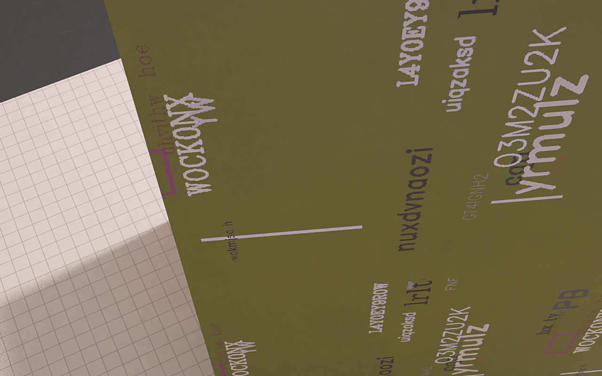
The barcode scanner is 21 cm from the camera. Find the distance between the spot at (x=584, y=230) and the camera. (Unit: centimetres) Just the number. 26.6
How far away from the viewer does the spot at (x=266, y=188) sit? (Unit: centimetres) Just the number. 23.1
